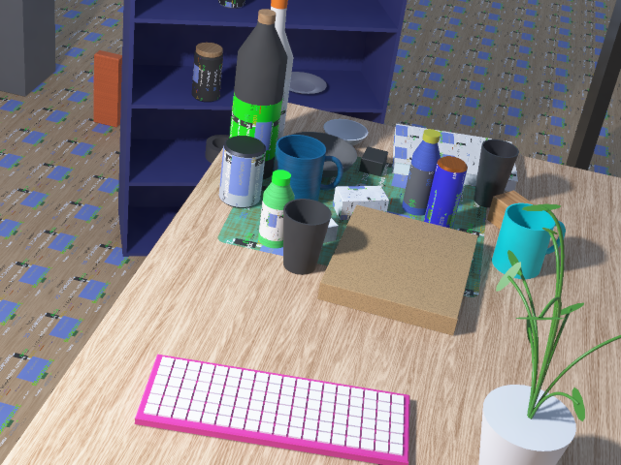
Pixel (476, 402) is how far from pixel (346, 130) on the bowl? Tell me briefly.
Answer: approx 0.79 m
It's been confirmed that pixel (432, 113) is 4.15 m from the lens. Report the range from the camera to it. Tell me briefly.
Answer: Depth: 4.15 m.
